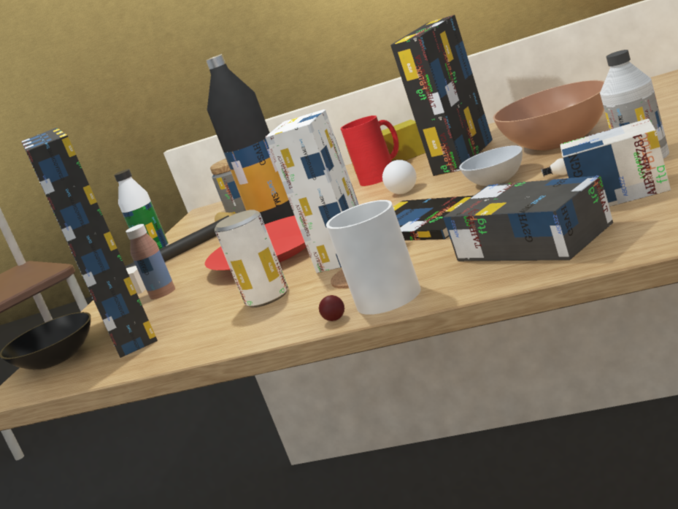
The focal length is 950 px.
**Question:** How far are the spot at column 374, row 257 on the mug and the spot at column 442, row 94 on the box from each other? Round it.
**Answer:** 0.56 m

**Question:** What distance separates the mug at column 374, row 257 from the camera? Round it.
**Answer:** 1.11 m

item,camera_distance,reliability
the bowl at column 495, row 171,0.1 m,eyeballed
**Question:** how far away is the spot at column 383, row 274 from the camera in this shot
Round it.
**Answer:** 1.12 m

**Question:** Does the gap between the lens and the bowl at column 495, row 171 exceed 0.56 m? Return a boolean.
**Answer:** true

